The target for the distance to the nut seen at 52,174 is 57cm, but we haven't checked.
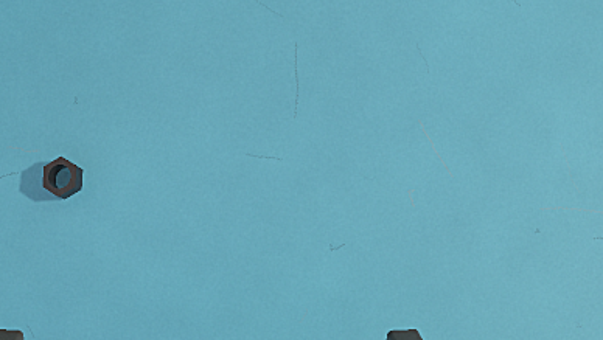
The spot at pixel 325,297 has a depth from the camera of 22cm.
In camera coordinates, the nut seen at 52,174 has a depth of 23cm.
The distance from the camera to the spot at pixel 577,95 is 23cm.
